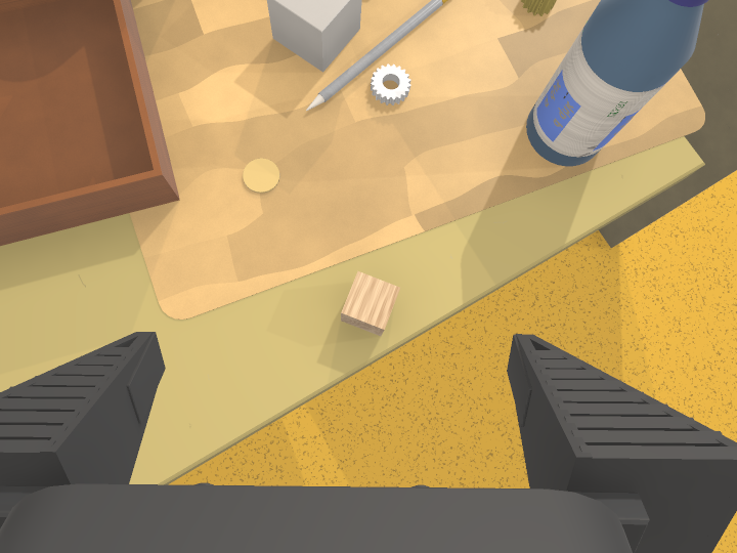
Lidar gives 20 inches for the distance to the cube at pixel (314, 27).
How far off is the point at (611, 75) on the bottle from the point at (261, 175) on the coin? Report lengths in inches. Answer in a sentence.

A straight line from the point at (261, 175) on the coin to the point at (611, 75) on the bottle would be 11.8 inches long.

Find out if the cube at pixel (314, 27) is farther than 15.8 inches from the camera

yes

